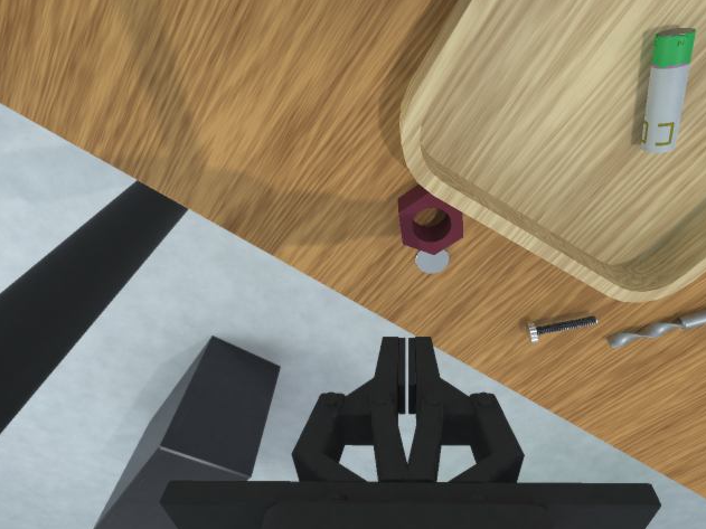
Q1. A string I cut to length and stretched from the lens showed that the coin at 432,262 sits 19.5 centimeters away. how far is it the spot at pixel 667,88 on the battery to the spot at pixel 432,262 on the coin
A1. Straight line: 11.1 centimeters.

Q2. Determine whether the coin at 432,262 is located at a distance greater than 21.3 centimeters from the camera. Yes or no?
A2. No.

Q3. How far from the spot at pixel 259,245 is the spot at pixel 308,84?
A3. I get 7.6 centimeters.

